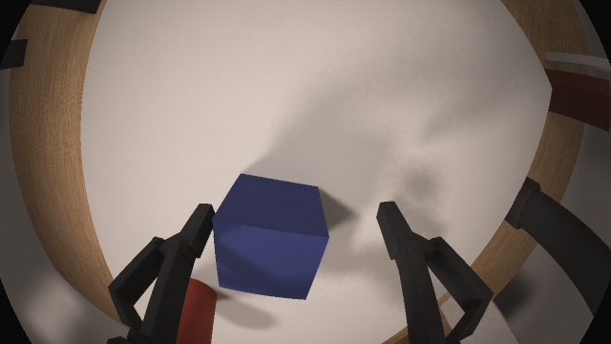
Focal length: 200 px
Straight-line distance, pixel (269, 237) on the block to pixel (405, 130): 13.2cm.
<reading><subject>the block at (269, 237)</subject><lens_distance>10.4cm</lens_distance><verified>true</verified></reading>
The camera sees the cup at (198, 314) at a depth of 16.5cm.
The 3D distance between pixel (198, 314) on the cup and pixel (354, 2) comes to 33.6cm.
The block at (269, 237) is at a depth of 10.4cm.
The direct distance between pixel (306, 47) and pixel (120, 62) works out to 17.6cm.
